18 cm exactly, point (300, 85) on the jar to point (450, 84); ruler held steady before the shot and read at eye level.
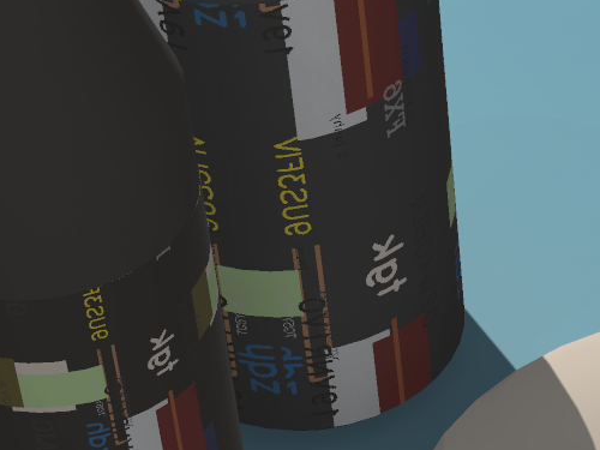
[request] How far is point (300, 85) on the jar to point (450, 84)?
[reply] 18 cm
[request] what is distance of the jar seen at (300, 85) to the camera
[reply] 59 cm
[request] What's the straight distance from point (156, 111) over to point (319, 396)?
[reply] 14.5 cm
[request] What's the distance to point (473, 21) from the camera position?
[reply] 78.7 cm
